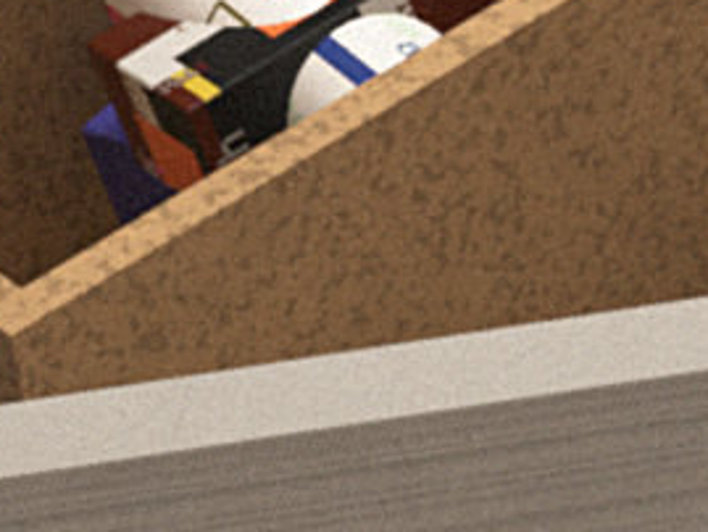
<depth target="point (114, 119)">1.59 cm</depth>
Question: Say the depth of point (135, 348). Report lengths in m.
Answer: 1.39 m

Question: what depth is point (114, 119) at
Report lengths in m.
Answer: Roughly 1.59 m. The 1.59 cm figure must have the wrong number or unit.

